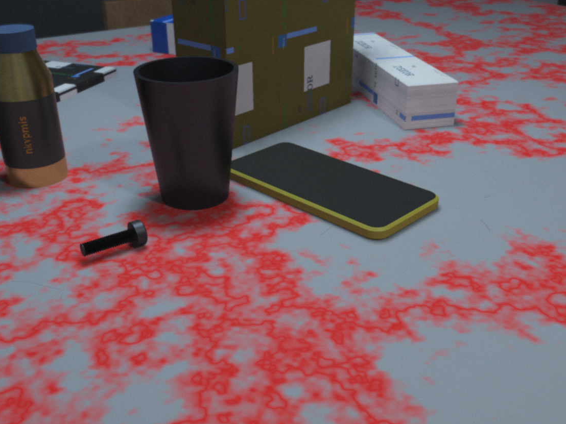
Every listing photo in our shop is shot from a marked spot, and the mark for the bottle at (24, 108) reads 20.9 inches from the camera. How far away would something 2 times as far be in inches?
41.8 inches
